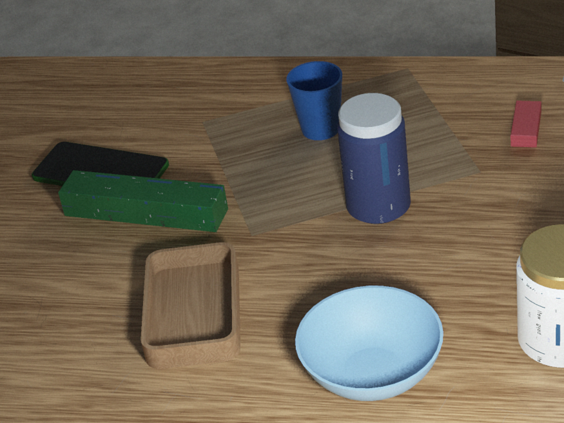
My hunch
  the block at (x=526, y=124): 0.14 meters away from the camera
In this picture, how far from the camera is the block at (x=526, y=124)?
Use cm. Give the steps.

True size ~ 3.1 cm
Edge pixels: (513, 122), (539, 125)
Size in pixels = sqrt((539 - 513)**2 + (125 - 122)**2) = 26 px
Focal length ~ 1330 px
Distance from the camera = focal length * true size / size in pixels = 1330 * 3.1 / 26 = 158.6 cm
